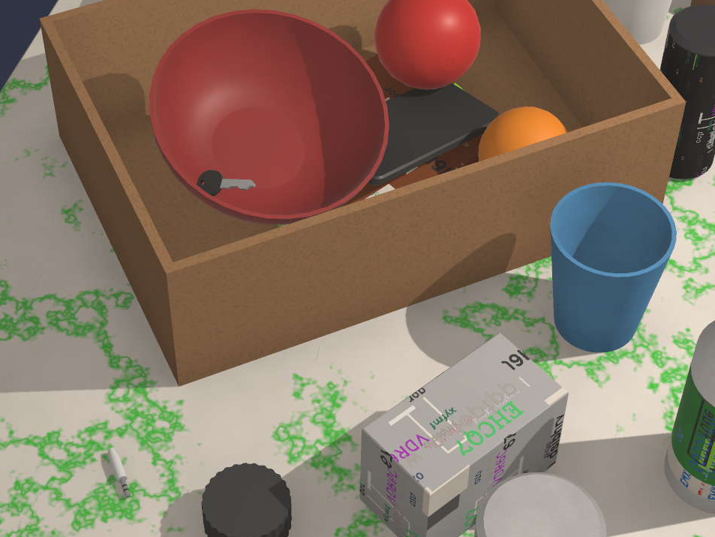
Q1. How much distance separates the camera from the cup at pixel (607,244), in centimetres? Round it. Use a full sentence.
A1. Seen from the camera, the cup at pixel (607,244) lies at a depth of 118 centimetres.

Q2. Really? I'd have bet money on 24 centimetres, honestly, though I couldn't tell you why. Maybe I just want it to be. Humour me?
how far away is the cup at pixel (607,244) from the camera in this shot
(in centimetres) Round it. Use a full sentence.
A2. In camera coordinates, the cup at pixel (607,244) has a depth of 118 centimetres.

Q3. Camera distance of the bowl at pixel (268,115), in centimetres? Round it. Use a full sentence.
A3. The depth of the bowl at pixel (268,115) is 123 centimetres.

